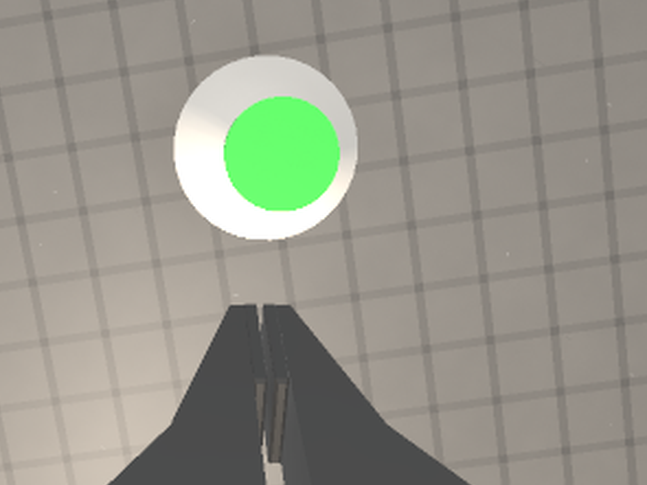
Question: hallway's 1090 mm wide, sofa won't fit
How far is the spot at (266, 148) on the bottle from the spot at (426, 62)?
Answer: 212 mm

